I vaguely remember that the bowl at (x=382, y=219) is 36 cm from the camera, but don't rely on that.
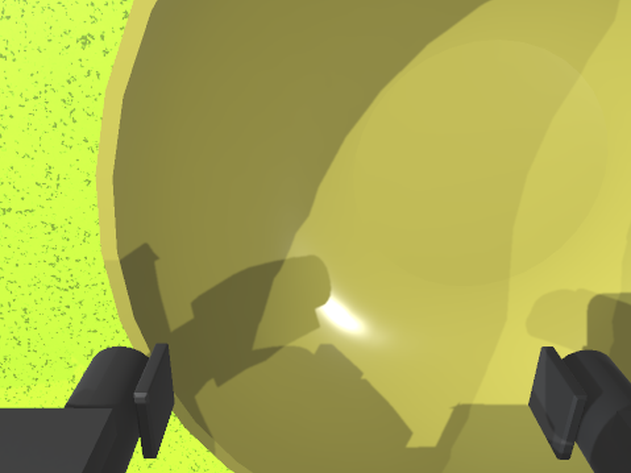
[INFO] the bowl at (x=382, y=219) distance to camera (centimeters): 15.4
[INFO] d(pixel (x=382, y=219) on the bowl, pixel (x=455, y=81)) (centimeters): 4.2
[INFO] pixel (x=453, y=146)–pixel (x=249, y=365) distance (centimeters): 8
